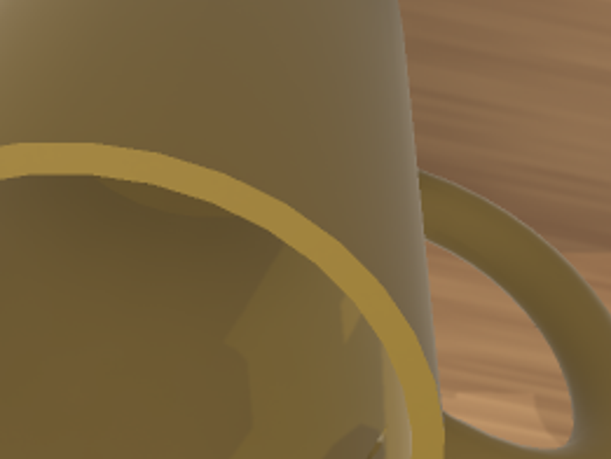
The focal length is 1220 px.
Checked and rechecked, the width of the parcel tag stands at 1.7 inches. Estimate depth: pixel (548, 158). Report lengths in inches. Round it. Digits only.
8
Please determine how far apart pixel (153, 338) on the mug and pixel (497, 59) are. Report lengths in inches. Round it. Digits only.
3
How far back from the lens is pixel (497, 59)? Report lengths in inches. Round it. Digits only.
8
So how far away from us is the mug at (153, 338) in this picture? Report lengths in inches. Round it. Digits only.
7
